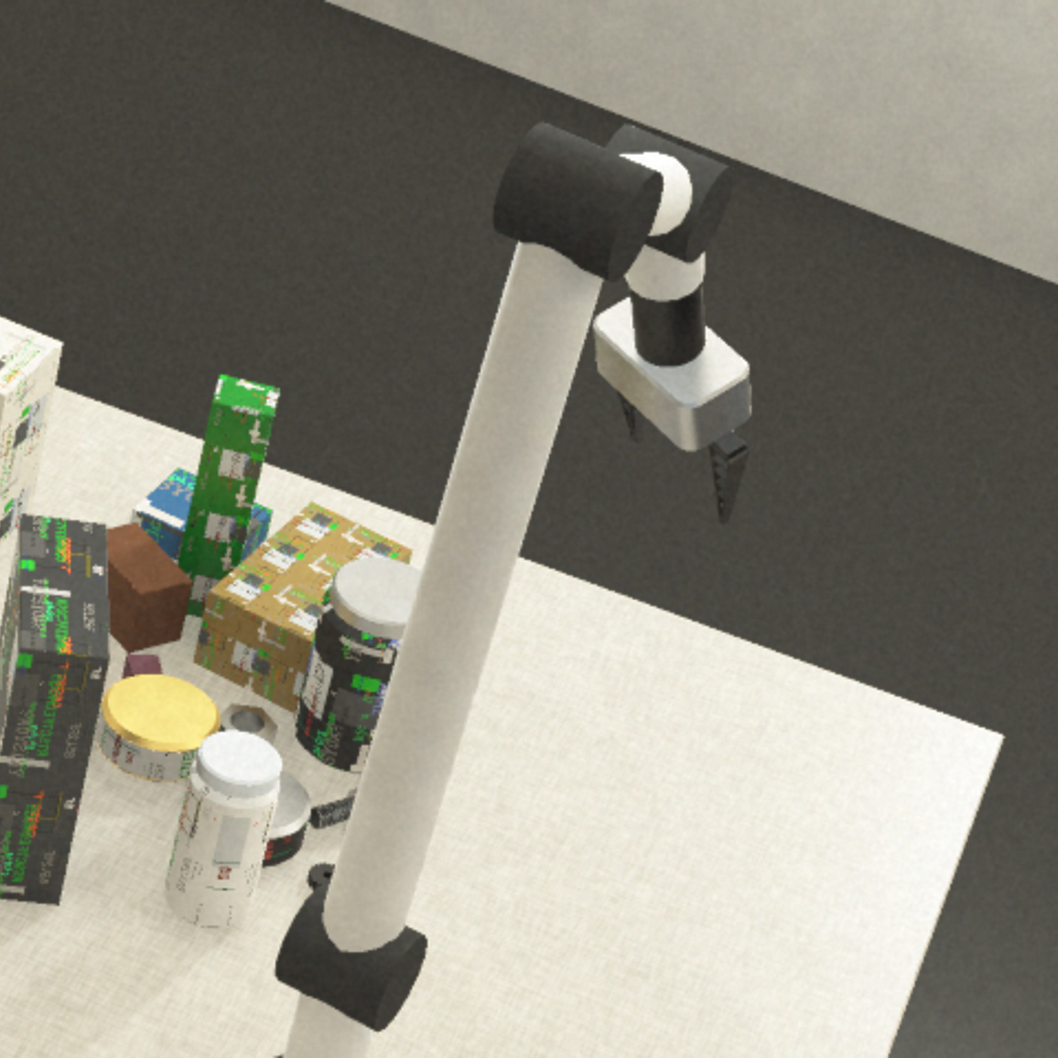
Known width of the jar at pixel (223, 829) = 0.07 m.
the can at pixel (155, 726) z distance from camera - 3.18 m.
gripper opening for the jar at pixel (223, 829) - 0.07 m.
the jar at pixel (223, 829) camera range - 2.98 m.
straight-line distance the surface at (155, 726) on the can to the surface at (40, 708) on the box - 0.27 m.
